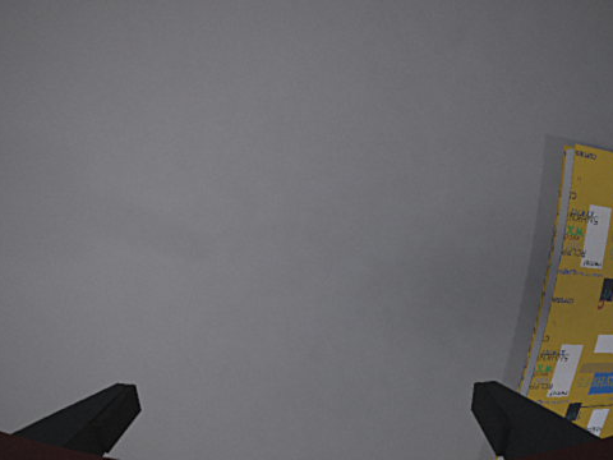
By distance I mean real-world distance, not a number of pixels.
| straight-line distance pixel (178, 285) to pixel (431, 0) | 196 mm. |
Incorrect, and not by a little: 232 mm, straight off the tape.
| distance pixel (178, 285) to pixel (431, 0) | 232 mm. |
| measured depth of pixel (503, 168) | 224 mm. |
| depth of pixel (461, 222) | 230 mm. |
